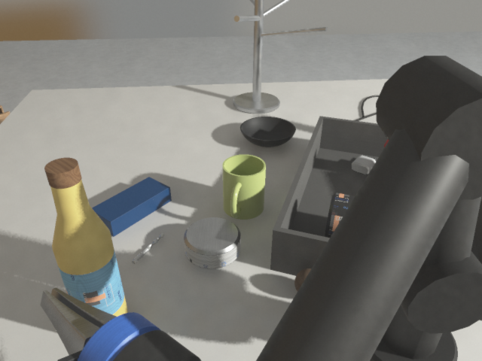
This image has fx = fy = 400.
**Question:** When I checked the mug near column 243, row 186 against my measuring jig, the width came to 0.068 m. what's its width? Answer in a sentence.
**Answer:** Measured across, the mug near column 243, row 186 comes to 0.068 m.

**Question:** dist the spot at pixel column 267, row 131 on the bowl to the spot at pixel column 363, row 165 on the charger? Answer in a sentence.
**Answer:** The segment joining the spot at pixel column 267, row 131 on the bowl and the spot at pixel column 363, row 165 on the charger has a length of 0.254 m.

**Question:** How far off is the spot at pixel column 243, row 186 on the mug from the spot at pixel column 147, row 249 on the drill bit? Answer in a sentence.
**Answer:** In the real scene, the spot at pixel column 147, row 249 on the drill bit and the spot at pixel column 243, row 186 on the mug are separated by 0.177 m, point to point.

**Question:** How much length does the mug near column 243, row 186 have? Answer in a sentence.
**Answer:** The true length of the mug near column 243, row 186, not its pixel size, is 0.111 m.

